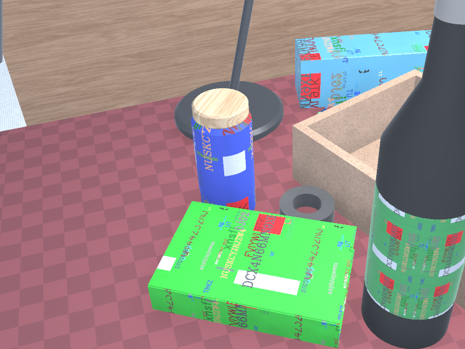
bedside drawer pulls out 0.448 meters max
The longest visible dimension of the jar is 0.123 meters.
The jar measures 0.058 meters across.
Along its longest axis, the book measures 0.174 meters.
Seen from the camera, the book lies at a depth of 0.518 meters.
